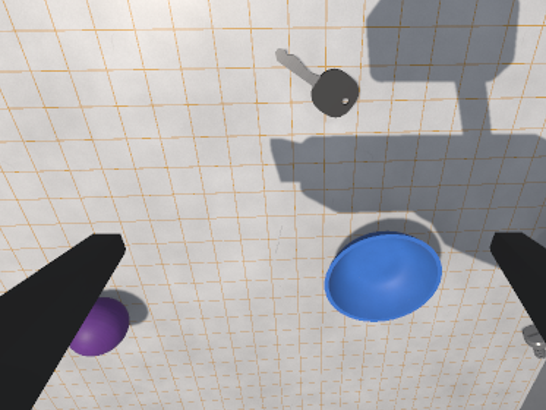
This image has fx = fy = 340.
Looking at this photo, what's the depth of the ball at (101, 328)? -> 25.3cm
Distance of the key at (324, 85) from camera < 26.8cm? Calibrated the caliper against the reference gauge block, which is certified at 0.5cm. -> yes
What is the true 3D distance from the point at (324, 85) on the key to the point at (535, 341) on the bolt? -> 28.7cm
